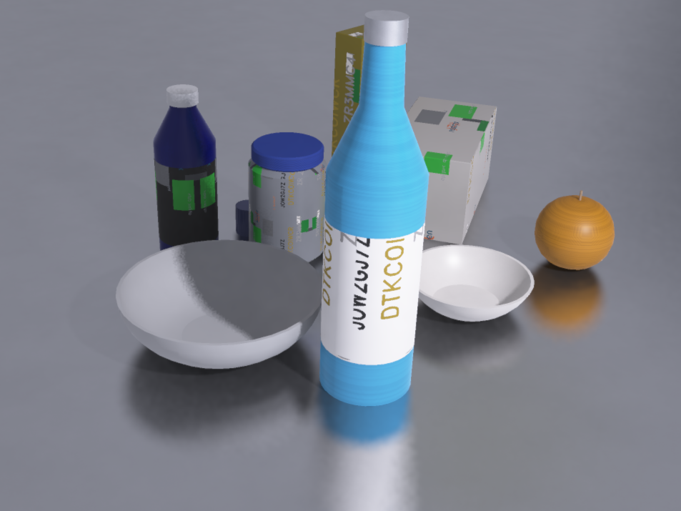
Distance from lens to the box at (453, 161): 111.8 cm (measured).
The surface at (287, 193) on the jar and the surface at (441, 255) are 19.4 cm apart.
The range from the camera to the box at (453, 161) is 111.8 cm.
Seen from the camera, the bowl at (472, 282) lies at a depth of 107 cm.
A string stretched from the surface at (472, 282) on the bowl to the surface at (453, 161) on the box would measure 15.3 cm.
